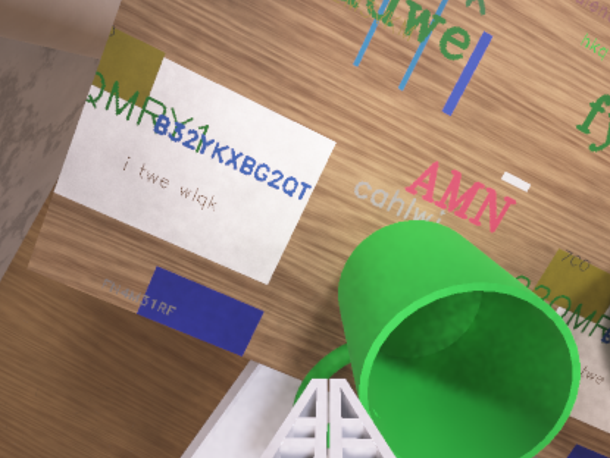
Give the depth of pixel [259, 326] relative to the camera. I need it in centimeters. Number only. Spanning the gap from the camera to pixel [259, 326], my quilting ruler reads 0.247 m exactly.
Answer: 24.7
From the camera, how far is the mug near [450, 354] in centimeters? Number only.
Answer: 24
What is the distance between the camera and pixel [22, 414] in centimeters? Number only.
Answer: 87.4
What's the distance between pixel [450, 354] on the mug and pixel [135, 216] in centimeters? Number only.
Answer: 15.9
